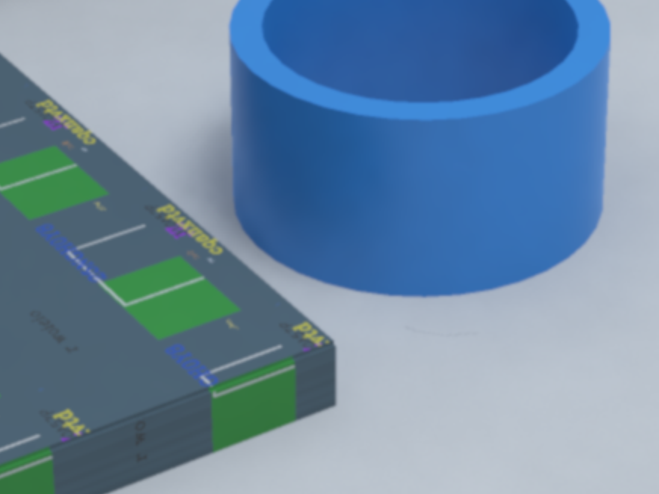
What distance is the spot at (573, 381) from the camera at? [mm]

I'd estimate 672 millimetres.

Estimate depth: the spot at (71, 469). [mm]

629 millimetres or so.

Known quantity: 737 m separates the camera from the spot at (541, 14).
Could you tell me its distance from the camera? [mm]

I think there's been a mix-up: it looks like 737 millimetres, not 737 m.

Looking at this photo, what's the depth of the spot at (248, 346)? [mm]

Somewhere near 654 millimetres.

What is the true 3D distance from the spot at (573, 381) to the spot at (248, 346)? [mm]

Just about 75 millimetres.

